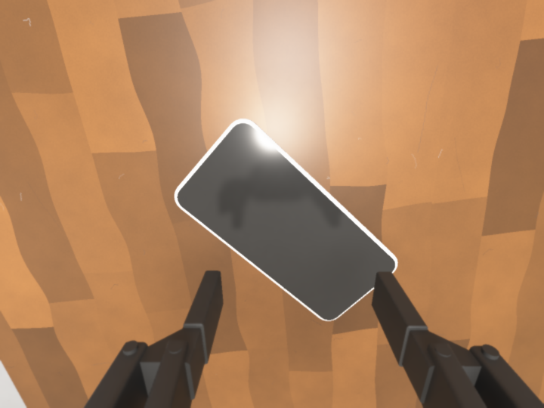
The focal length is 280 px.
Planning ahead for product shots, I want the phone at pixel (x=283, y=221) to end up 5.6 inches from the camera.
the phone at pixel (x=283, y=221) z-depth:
6.9 inches
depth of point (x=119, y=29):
5.8 inches
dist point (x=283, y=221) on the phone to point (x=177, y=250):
3.1 inches
